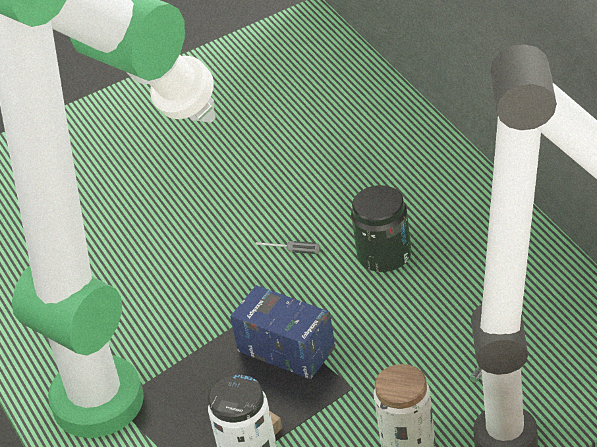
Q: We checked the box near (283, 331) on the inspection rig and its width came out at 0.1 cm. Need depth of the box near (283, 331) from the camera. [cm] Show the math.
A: 0.1 cm can't be right, so I'll go by the picture.
Real span ≈ 9.5 cm
Endpoints: (270, 363), (295, 299)
Apparent span = √((295 − 270)² + (363 − 299)²) = 69 px
Focal length ≈ 1710 px
Depth = focal length × real span / apparent span = 1710 × 9.5 / 69 = 235.4 cm
